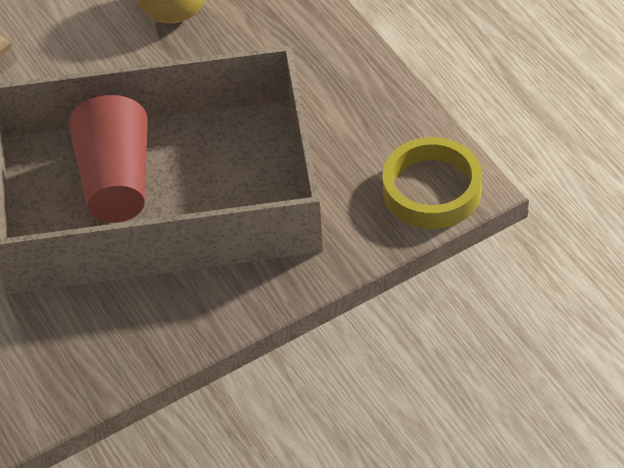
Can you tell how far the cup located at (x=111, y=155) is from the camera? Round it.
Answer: Approximately 1.9 meters.
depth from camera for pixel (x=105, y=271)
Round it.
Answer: Approximately 1.9 meters.
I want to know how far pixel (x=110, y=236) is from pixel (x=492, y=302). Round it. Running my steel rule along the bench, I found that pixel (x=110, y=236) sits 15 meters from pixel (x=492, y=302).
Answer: About 0.9 meters, going by the photo. Is 15 meters a typo?
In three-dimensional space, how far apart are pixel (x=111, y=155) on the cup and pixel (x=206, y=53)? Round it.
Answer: Approximately 0.2 meters.
